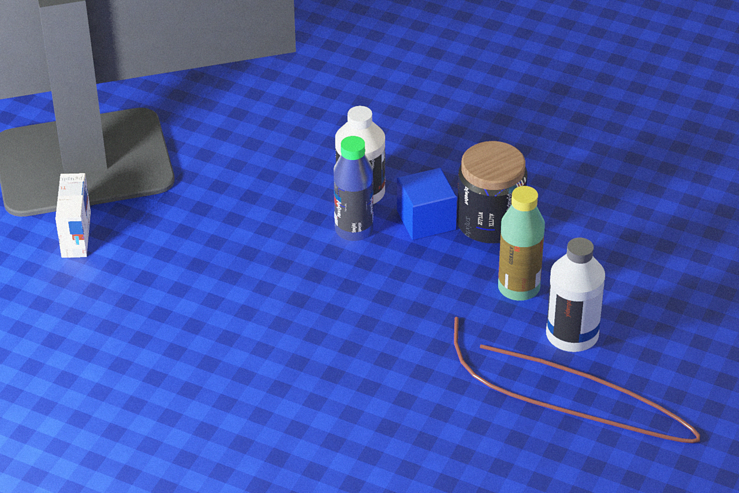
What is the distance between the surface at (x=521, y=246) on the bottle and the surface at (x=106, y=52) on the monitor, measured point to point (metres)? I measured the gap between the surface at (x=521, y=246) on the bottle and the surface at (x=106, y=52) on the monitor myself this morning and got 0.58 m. 0.58 m
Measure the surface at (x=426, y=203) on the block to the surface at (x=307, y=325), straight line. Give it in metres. Around 0.22 m
